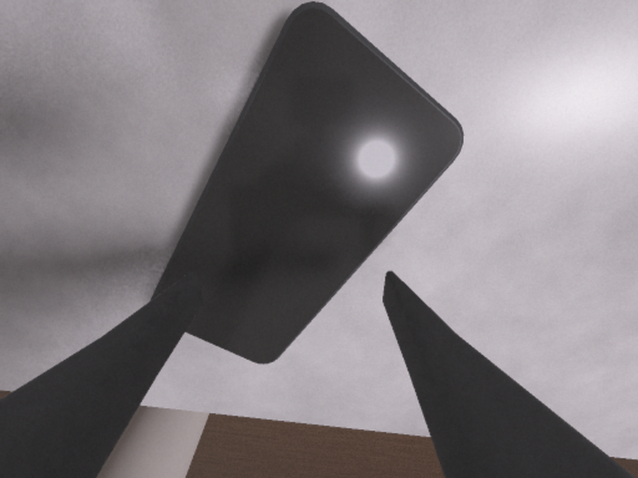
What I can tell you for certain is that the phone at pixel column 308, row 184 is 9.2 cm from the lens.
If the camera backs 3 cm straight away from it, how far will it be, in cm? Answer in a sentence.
That would be 12.2 cm.
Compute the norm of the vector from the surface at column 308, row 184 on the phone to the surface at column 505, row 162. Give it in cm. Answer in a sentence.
The Euclidean distance from the surface at column 308, row 184 on the phone to the surface at column 505, row 162 measures 7.4 cm.
